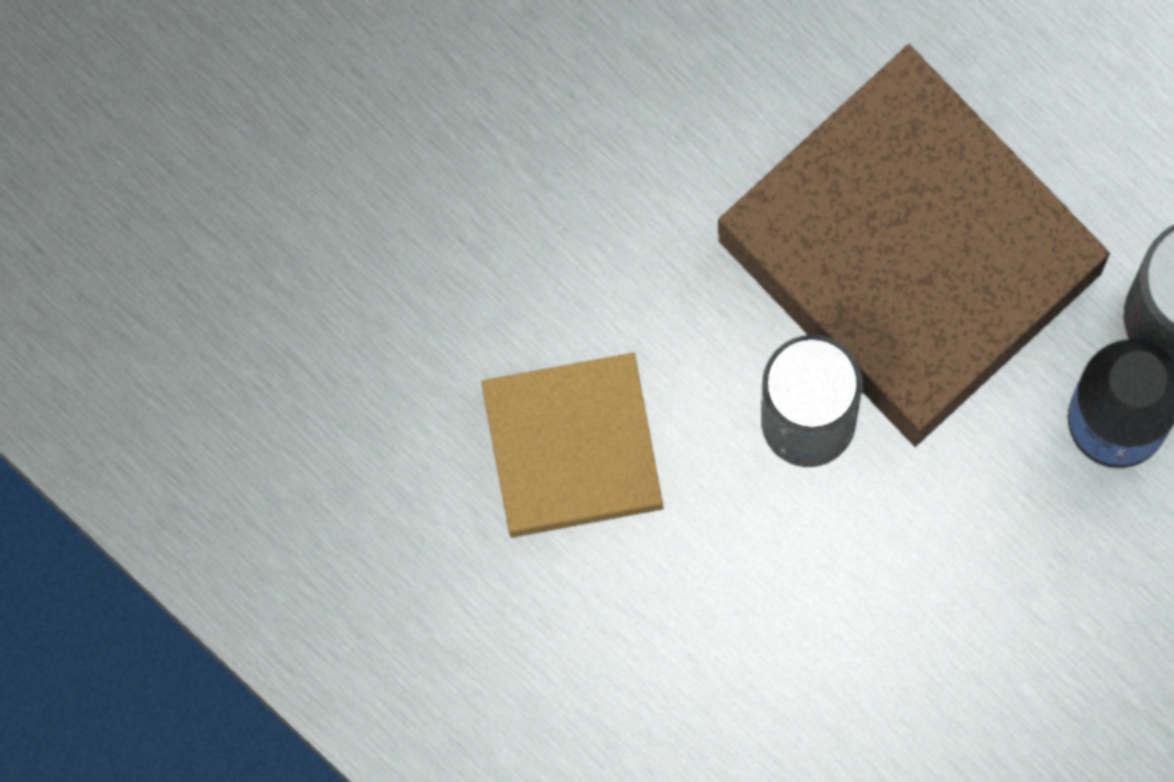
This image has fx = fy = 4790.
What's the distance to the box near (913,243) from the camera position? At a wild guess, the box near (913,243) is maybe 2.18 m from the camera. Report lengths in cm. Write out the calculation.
True size ≈ 16.3 cm
Endpoints: (808, 136), (1015, 353)
Size in the image = √((1015 − 808)² + (353 − 136)²) = 300 px
Depth = focal length × true size ÷ size in the image = 4790 × 16.3 ÷ 300 = 260.3 cm
